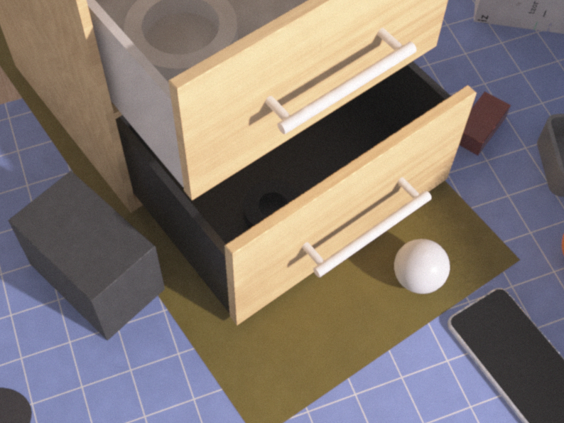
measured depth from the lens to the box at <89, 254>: 32.8 inches
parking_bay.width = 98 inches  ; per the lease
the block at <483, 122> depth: 39.8 inches
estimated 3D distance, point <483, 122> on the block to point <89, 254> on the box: 18.8 inches
